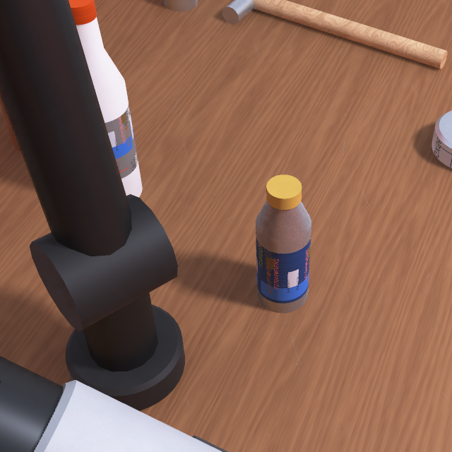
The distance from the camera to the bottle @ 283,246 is 67.9 centimetres.
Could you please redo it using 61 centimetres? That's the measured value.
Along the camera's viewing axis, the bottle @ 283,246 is 61 centimetres out.
